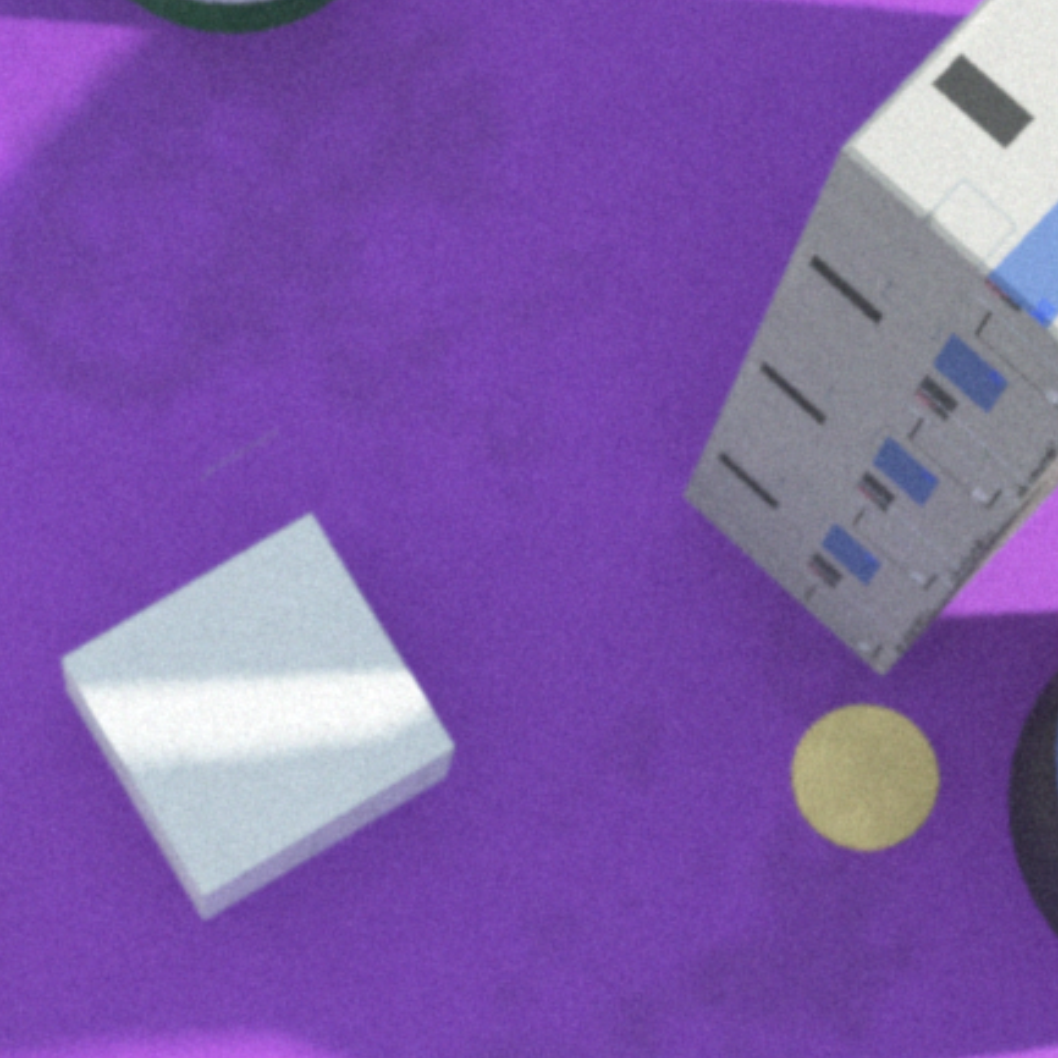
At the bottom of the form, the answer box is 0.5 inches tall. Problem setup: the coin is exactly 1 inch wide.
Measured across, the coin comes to 1 inch.
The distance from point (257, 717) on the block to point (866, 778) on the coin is 4.4 inches.
